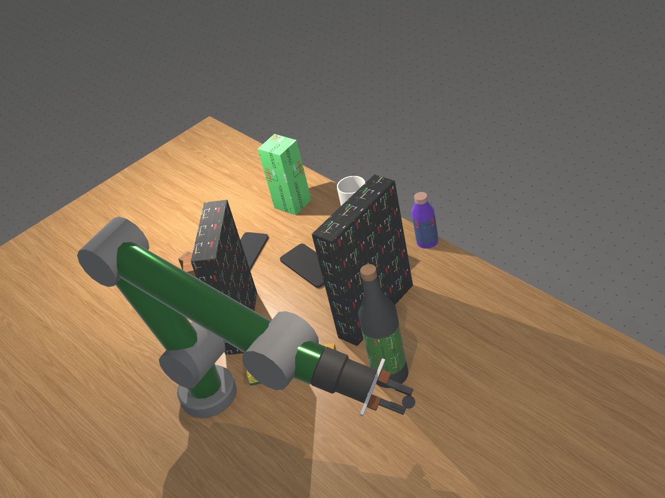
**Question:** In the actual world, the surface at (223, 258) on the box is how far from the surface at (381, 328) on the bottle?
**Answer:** 38 centimetres

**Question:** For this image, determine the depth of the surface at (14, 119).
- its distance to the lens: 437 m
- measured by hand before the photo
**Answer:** I think there's been a mix-up: it looks like 437 centimetres, not 437 m.

